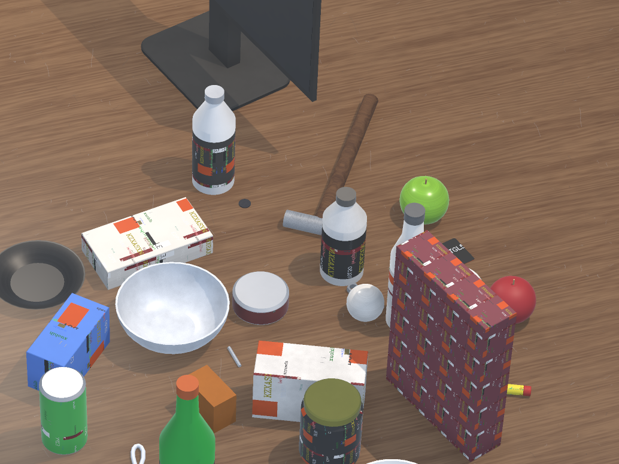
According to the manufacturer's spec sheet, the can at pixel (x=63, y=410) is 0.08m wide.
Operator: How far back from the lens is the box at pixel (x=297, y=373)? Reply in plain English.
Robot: The box at pixel (x=297, y=373) is at a depth of 5.09m.
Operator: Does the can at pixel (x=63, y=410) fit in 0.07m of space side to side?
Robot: nope
